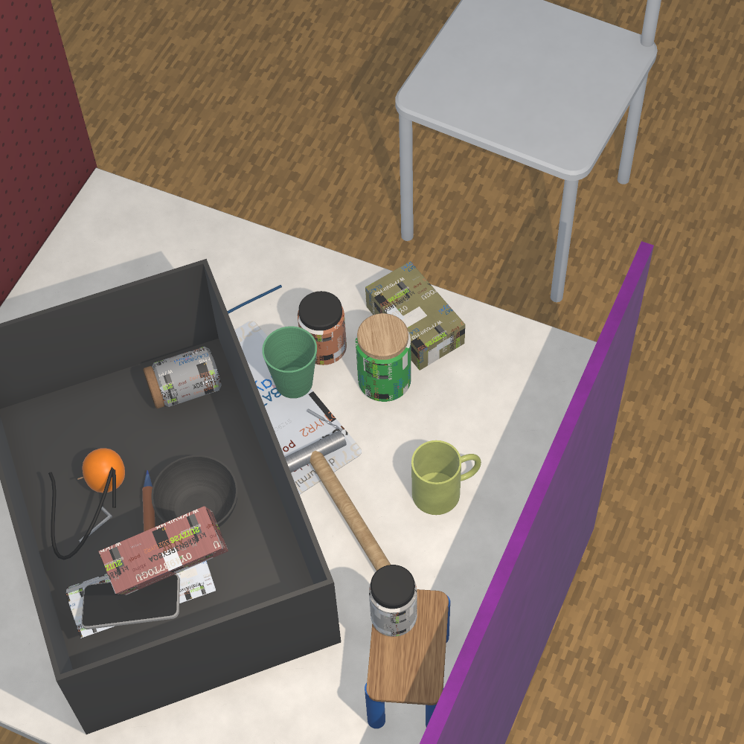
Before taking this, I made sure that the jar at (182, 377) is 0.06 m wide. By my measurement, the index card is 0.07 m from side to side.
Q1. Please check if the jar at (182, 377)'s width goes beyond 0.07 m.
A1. No

